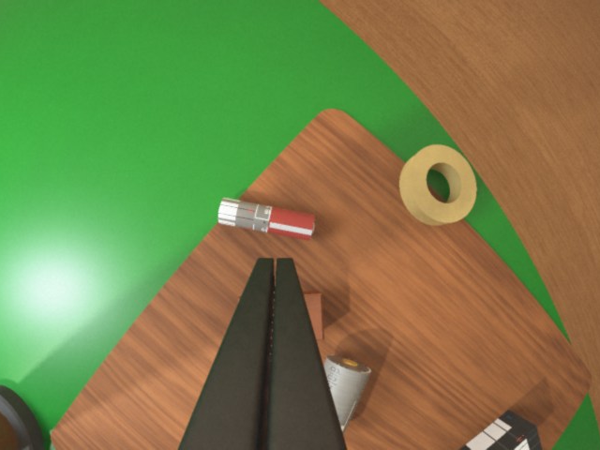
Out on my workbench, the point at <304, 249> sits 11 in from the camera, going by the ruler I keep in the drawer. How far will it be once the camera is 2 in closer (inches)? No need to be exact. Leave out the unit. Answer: 9
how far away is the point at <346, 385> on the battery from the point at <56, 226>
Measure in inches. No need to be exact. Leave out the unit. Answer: 13
